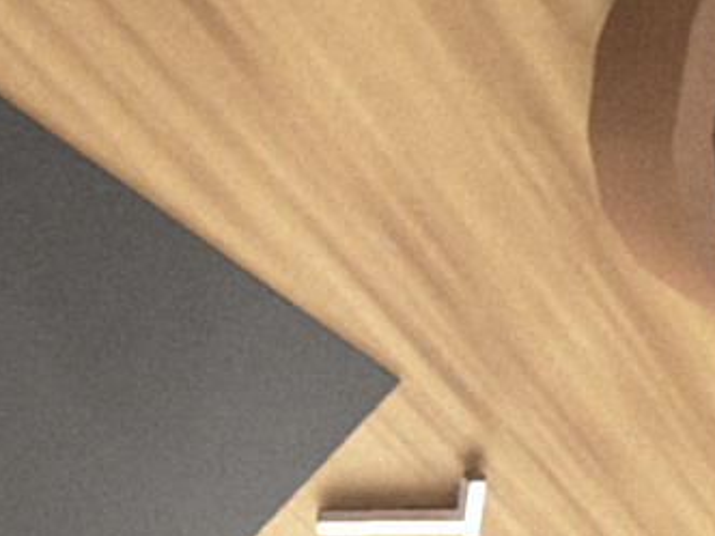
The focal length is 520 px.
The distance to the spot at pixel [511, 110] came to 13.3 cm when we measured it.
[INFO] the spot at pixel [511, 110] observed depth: 13.3 cm
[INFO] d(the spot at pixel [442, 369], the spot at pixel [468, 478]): 3.8 cm
